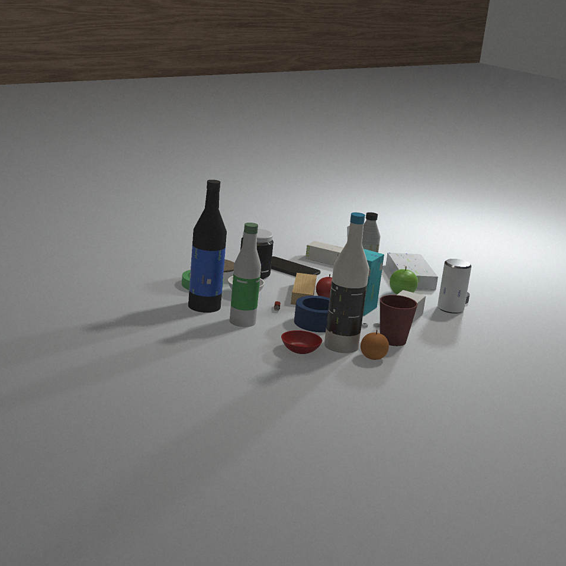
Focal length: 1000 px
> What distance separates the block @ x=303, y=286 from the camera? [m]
2.42 m
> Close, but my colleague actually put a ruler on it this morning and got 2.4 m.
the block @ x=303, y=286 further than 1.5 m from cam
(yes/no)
Yes
